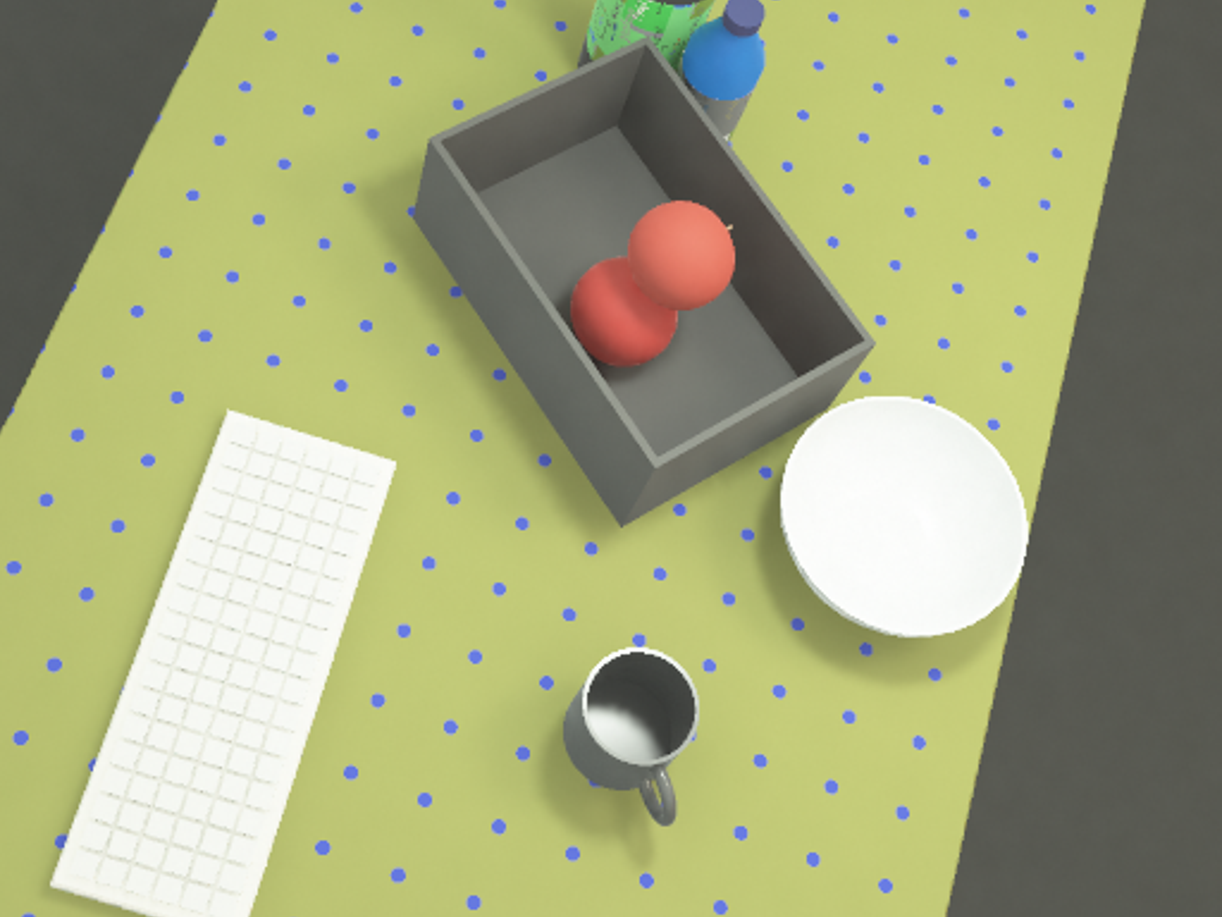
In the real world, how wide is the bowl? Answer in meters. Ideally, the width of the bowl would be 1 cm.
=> 0.18
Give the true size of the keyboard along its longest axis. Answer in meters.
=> 0.35
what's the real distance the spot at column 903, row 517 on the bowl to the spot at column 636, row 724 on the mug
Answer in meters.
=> 0.27
